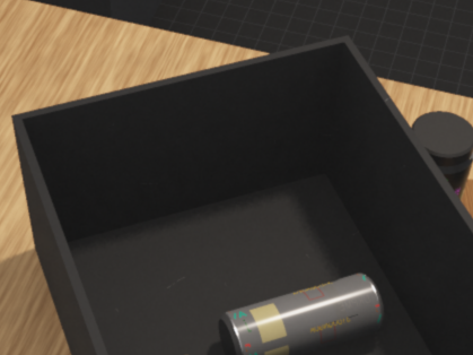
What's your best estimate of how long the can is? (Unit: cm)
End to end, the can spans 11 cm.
11 cm
